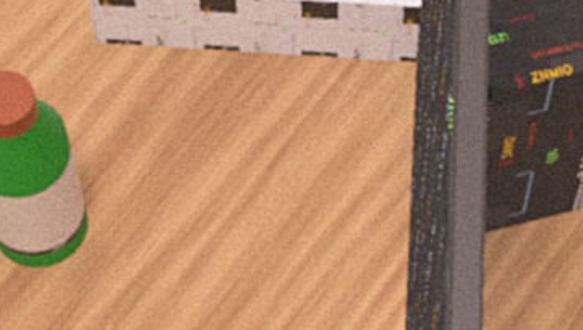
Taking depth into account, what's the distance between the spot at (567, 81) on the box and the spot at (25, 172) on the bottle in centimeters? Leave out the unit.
26.3
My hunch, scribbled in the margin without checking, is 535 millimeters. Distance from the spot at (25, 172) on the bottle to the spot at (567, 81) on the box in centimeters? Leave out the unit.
26.3
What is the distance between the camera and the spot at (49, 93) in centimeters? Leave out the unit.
101.5
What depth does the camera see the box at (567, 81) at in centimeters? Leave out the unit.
84.8
